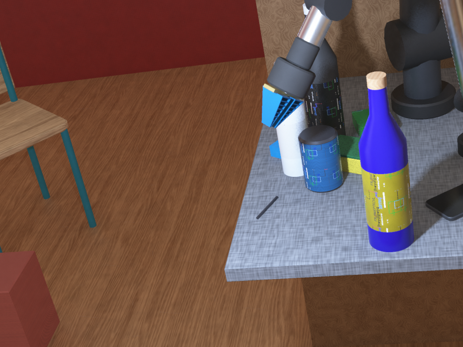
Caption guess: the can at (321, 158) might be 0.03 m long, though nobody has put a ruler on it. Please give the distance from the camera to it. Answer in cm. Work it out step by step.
True size ~ 12.6 cm
Edges: (316, 125), (325, 192)
Size in the image = sqrt((325 - 316)**2 + (192 - 125)**2) = 68 px
Focal length ~ 820 px
Depth = focal length * true size / size in the image = 820 * 12.6 / 68 = 151.9 cm
